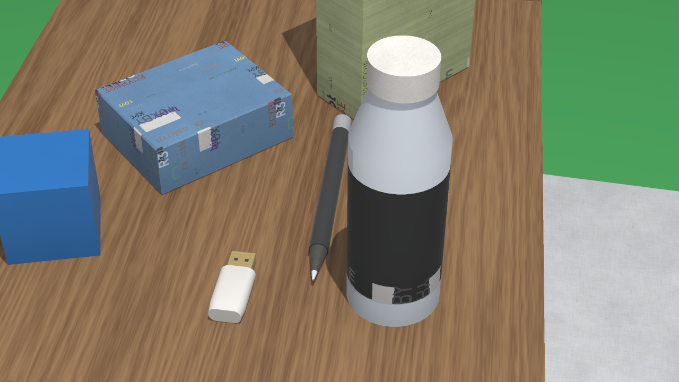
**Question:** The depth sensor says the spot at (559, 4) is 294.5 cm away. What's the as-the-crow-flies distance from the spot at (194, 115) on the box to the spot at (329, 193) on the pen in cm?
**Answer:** It comes to 7.3 cm.

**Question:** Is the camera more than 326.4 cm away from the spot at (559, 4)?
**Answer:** no

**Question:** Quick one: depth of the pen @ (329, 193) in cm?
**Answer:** It's 51.6 cm away.

